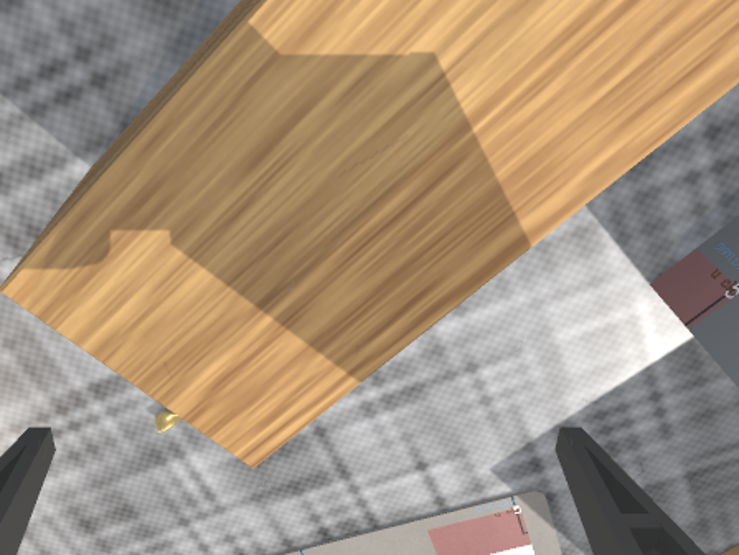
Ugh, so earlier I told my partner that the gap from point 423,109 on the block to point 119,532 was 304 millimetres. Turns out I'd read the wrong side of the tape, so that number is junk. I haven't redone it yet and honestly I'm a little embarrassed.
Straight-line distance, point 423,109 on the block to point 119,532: 141 millimetres.
